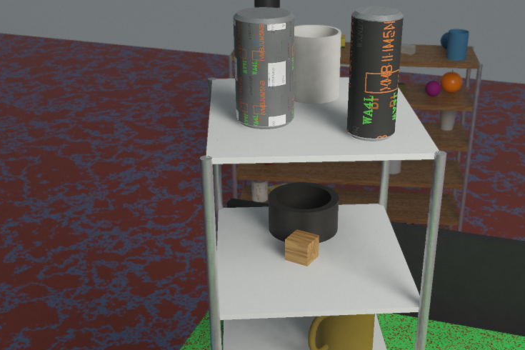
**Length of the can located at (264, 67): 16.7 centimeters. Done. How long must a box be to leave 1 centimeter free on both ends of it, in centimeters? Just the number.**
18.7

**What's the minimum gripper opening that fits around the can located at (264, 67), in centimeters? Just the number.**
8.2

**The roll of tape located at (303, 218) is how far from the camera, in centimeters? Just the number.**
125

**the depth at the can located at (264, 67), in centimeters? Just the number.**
101.6

